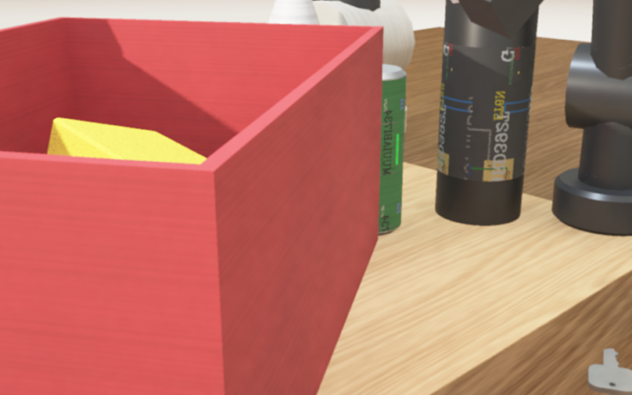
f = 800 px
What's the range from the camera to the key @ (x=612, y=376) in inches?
17.6
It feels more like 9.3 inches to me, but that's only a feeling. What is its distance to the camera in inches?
17.6
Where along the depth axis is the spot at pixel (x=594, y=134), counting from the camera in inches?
26
